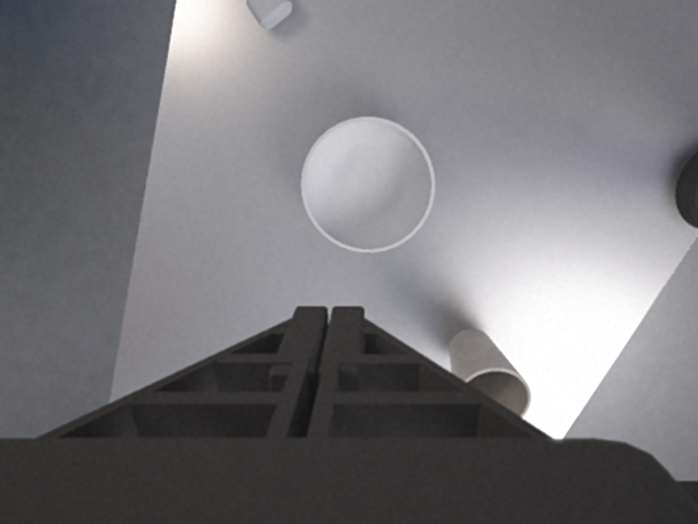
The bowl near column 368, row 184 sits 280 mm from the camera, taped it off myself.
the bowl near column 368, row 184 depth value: 280 mm
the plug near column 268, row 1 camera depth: 237 mm
